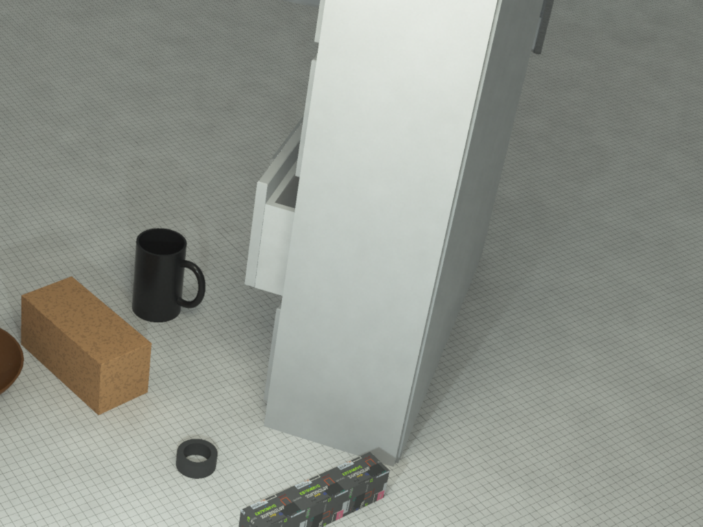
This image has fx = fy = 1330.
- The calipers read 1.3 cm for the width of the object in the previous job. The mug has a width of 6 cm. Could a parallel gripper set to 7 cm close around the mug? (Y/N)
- Y.
